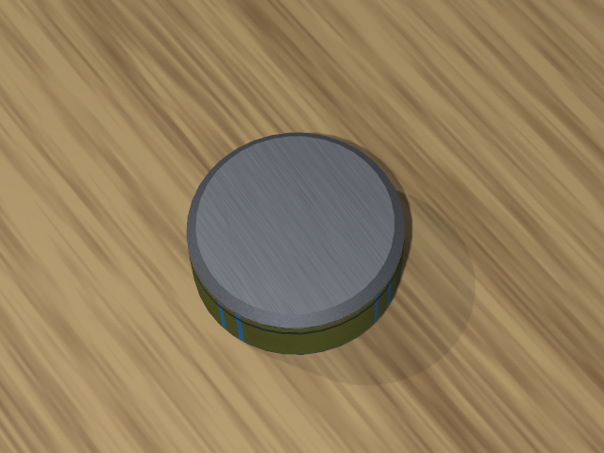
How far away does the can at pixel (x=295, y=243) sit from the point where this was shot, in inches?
Depth: 23.6 inches.

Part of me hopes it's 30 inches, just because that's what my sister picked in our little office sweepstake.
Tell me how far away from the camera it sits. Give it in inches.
Its depth is about 23.6 inches.

